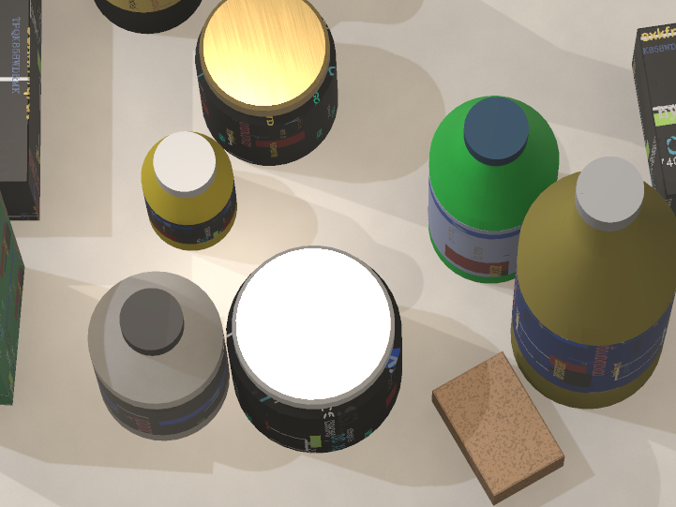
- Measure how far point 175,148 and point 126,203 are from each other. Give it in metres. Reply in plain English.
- From point 175,148 to point 126,203 it is 0.1 meters.
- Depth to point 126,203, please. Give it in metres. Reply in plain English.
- The distance between the lens and point 126,203 is 2.6 meters.
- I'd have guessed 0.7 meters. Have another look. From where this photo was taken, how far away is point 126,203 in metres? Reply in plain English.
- Along the camera's viewing axis, point 126,203 is 2.6 meters out.
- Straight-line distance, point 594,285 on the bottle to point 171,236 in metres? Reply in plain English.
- Taking depth into account, point 594,285 on the bottle and point 171,236 are 0.3 meters apart.
